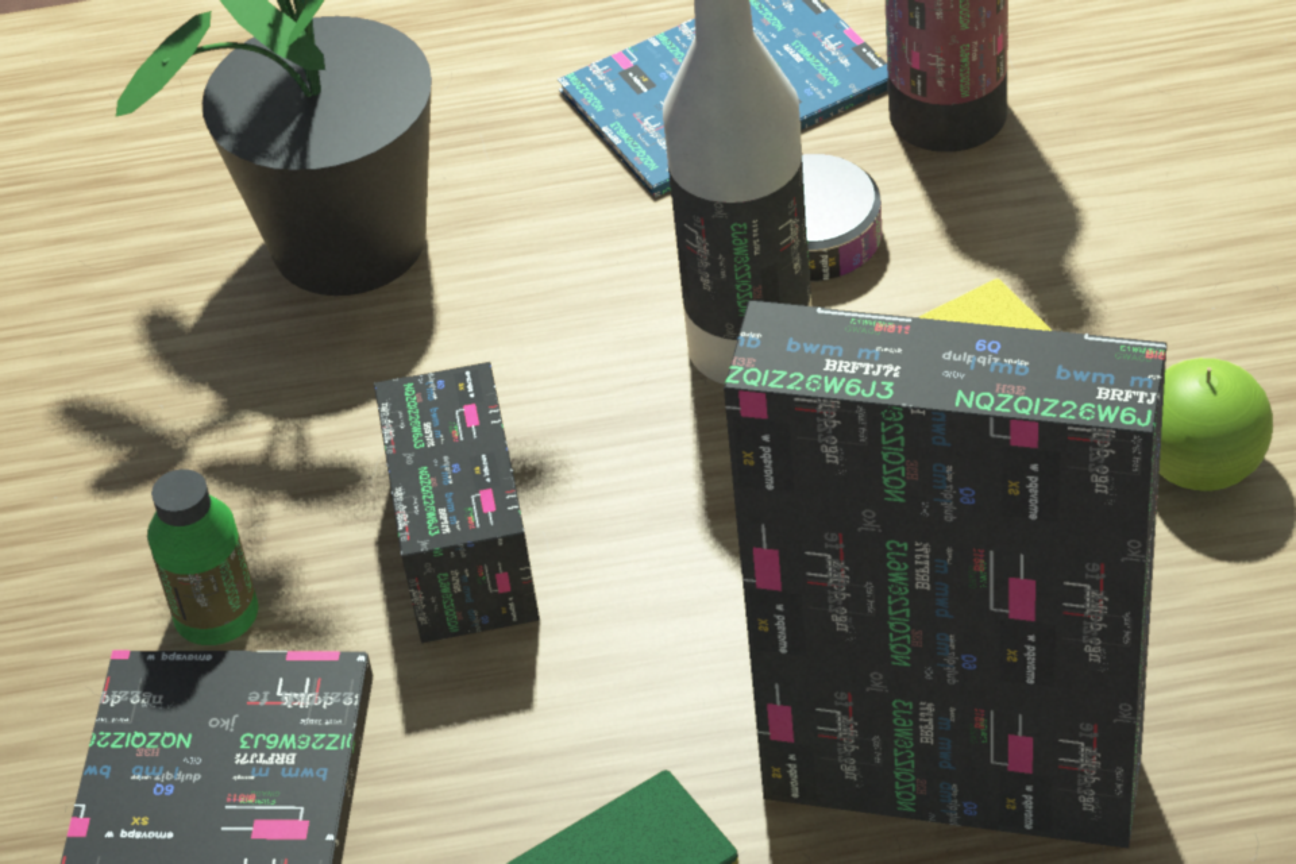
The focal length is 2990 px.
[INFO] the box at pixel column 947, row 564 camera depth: 139cm
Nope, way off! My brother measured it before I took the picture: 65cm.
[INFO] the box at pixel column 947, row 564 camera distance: 65cm
